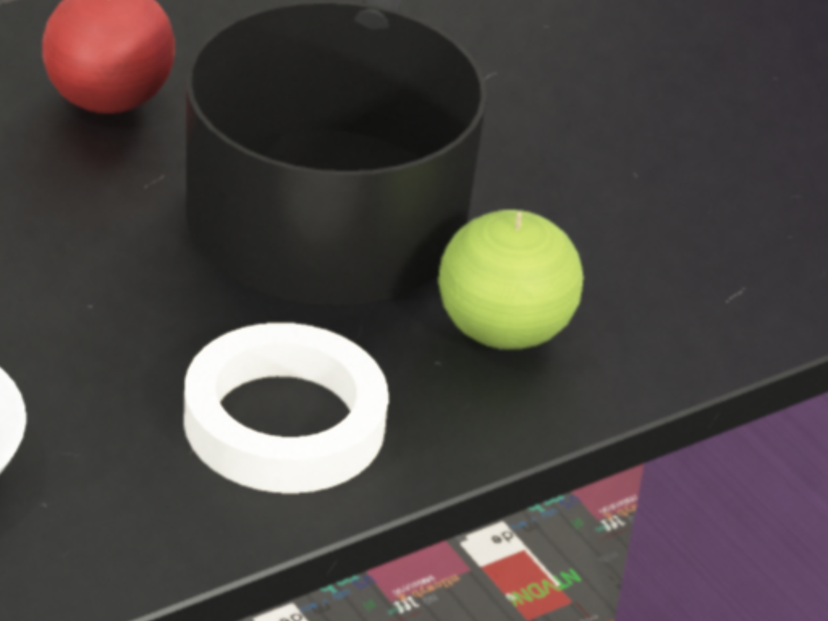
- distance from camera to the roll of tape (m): 1.4
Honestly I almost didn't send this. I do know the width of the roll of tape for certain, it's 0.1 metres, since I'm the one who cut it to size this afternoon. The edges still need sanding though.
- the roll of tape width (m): 0.1
